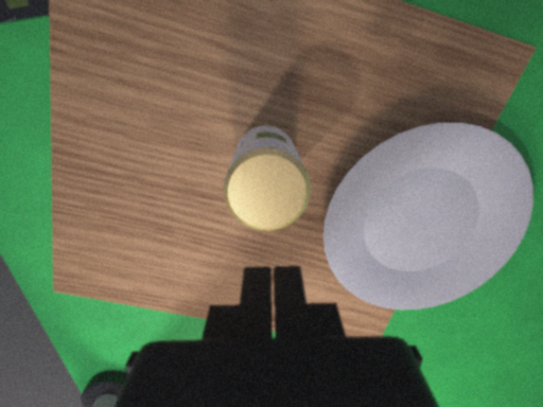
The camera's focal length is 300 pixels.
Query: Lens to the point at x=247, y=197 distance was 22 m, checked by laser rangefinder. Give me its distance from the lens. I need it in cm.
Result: About 22 cm, going by the photo. Is 22 m a typo?
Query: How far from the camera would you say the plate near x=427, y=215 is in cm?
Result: 36.2 cm
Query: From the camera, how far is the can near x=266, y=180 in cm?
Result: 21.5 cm
